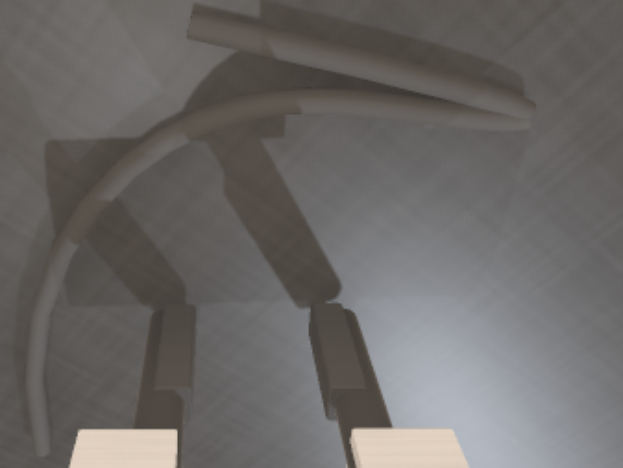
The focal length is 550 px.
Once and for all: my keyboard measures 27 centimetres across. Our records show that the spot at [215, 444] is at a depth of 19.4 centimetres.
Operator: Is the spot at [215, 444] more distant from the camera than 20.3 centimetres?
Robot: no
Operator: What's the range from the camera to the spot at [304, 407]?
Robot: 19 centimetres
